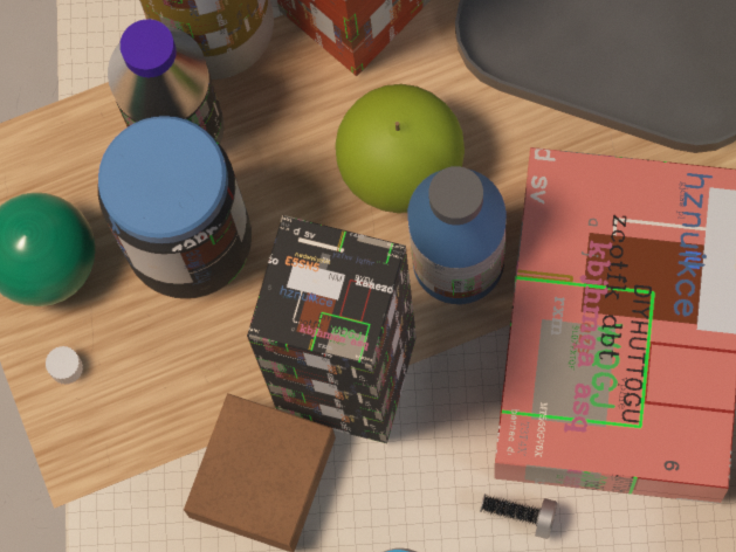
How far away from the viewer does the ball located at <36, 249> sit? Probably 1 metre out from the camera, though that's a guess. 1.37 metres.
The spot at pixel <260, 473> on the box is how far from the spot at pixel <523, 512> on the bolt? 0.15 metres.
